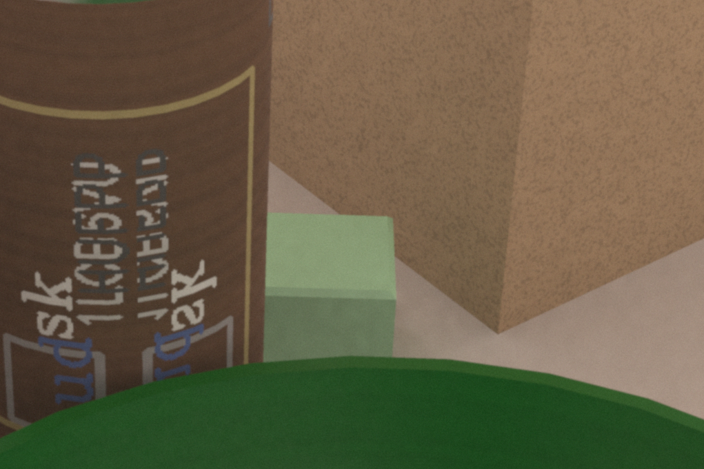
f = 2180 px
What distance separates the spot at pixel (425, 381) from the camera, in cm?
34.9 centimeters

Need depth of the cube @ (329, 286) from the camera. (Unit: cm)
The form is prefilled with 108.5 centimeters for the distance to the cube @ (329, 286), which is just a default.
42.5 centimeters

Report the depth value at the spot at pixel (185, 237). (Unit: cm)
33.5 centimeters

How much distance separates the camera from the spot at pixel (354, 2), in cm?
46.3 centimeters

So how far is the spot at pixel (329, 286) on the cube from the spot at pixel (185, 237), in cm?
9.3 centimeters

